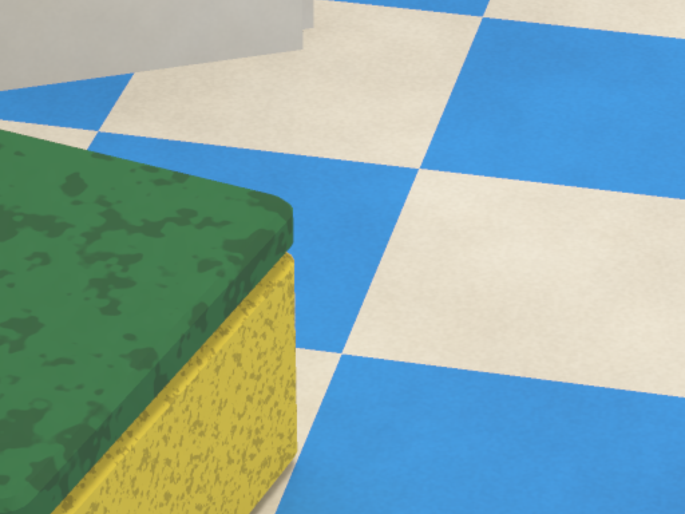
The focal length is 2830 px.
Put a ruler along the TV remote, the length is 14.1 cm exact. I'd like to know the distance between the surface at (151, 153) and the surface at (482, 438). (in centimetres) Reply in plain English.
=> 8.3 cm
